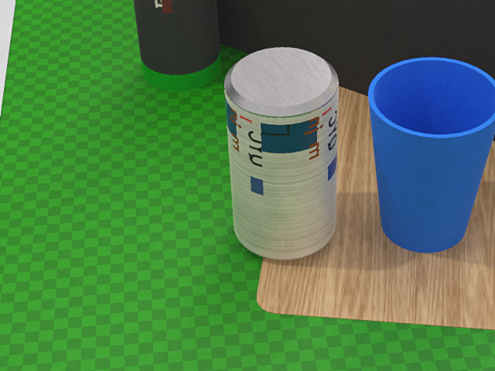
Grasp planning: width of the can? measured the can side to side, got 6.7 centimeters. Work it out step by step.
Real span ~ 6.7 cm, as given
So the width is 6.7 cm.
